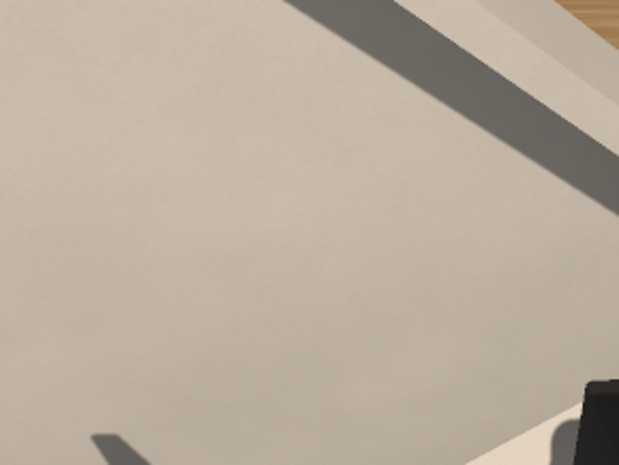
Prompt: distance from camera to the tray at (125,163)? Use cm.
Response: About 13 centimeters.

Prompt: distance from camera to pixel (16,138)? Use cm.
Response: About 13 centimeters.

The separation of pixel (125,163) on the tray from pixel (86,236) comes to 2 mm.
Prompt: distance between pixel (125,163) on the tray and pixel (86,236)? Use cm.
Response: That 2 mm doesn't fit this picture. I'd estimate 2 centimeters.

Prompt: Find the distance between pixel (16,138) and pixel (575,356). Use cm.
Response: About 11 centimeters.

